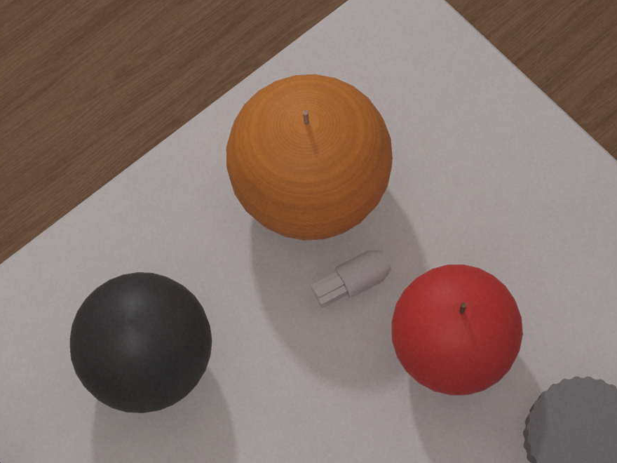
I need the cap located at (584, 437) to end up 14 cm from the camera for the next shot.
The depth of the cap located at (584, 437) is 54 cm.
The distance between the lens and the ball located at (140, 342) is 51 cm.
